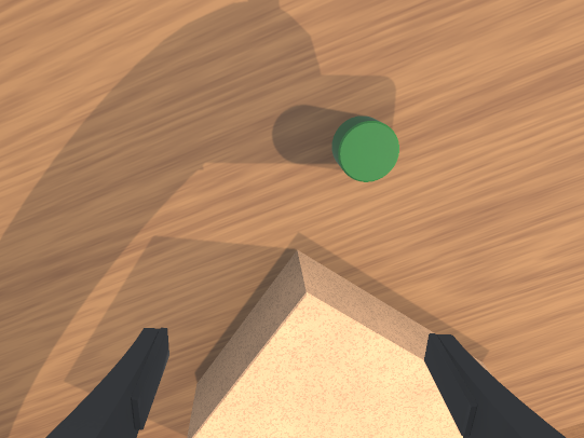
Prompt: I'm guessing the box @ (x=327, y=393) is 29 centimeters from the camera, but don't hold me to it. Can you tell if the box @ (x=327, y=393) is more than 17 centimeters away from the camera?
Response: yes

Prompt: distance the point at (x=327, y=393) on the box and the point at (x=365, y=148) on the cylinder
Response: approximately 13.6 centimeters

